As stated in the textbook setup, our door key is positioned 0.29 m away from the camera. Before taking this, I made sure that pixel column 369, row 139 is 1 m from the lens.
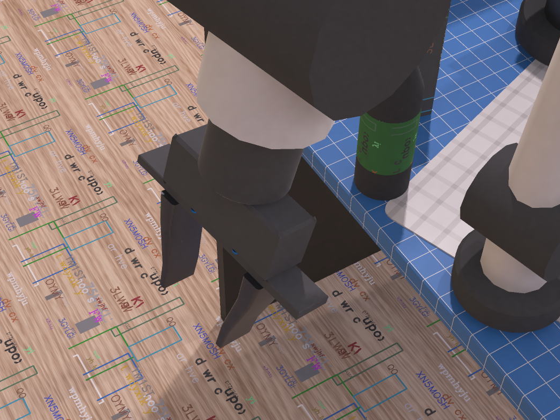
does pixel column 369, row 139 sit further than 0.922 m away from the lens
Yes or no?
yes

